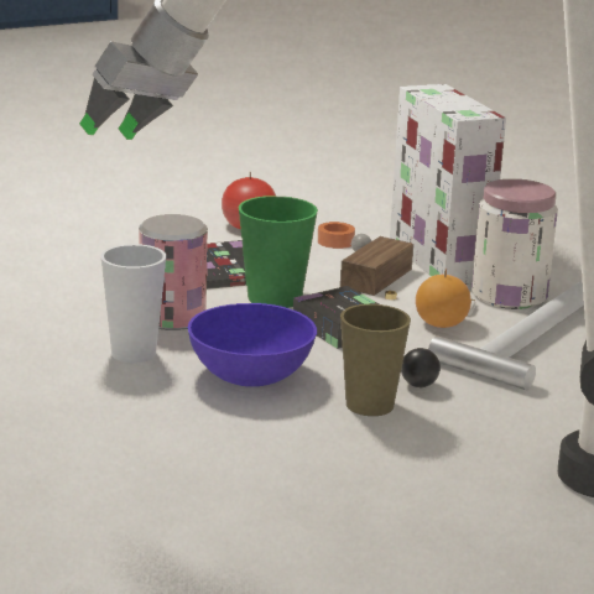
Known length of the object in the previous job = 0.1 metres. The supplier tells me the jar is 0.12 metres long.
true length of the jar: 0.12 metres
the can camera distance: 1.27 metres
